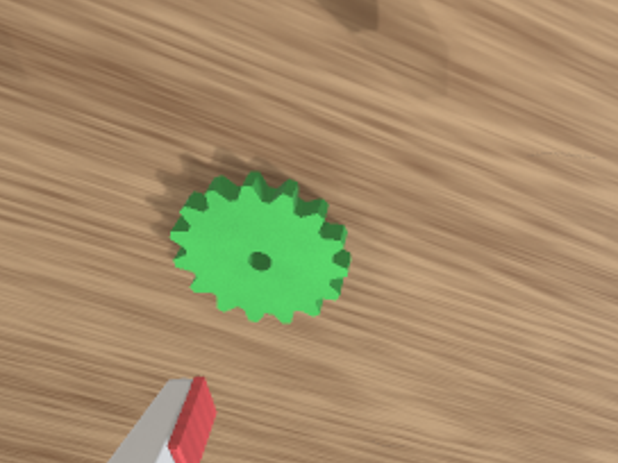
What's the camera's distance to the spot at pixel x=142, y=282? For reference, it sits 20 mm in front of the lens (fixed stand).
That 20 mm doesn't fit this picture. I'd estimate 19.9cm.

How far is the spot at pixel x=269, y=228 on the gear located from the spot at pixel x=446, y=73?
6.3cm

